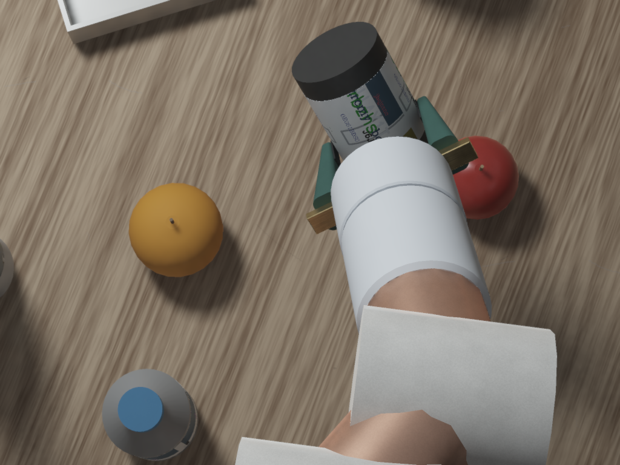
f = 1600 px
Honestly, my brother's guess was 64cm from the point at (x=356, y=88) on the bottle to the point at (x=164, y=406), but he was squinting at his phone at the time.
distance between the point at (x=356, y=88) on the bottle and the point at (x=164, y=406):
26.6cm
